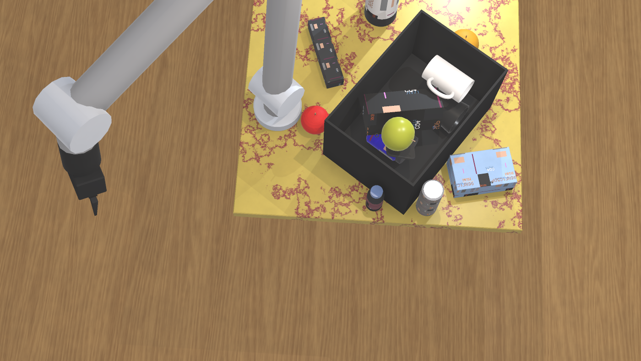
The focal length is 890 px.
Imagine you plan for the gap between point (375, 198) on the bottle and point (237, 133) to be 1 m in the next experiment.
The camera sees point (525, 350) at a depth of 3 m.
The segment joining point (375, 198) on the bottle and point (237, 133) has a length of 1.18 m.
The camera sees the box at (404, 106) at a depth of 2.15 m.
